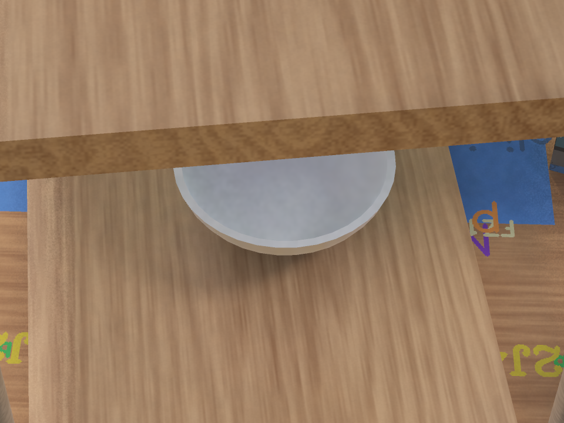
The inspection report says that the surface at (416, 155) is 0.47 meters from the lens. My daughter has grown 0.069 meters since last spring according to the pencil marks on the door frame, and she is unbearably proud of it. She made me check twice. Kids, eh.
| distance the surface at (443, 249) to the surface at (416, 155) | 0.038 meters |
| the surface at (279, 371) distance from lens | 0.418 meters |
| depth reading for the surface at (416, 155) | 0.47 meters |
